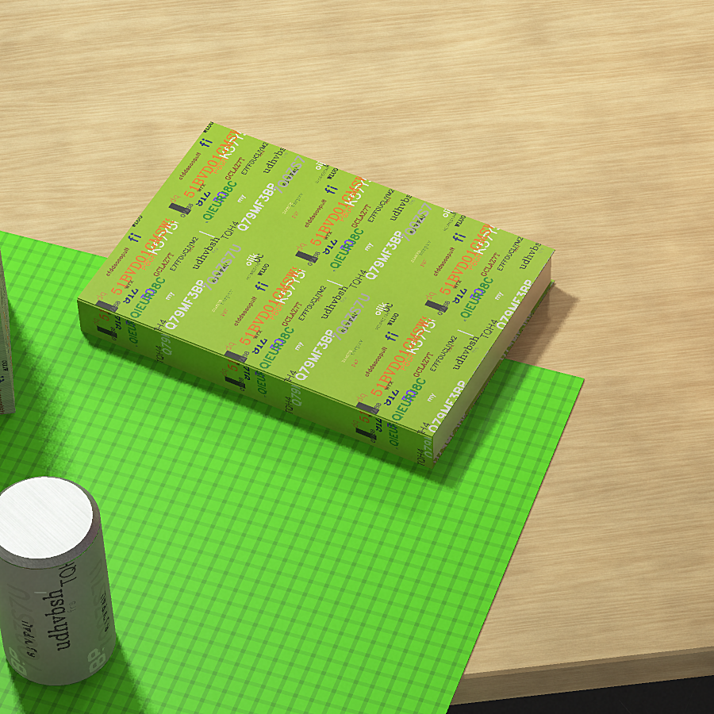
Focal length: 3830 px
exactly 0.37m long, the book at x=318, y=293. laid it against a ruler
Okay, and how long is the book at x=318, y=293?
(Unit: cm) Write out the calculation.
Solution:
True size = 37.0 cm, as given
There's nothing to calculate: the length is 37.0 cm.
